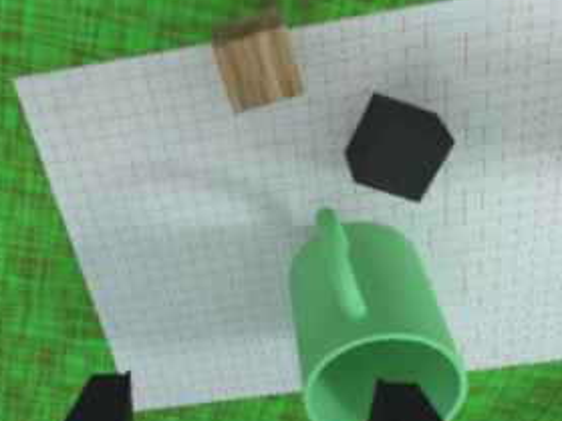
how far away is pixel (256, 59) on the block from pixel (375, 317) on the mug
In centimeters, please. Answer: Around 12cm
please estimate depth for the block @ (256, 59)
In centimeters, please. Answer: Around 29cm
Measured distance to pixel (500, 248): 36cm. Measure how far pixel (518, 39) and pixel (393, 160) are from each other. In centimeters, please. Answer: Around 7cm
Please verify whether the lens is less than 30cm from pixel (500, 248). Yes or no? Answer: No
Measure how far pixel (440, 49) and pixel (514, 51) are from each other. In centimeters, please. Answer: Around 3cm
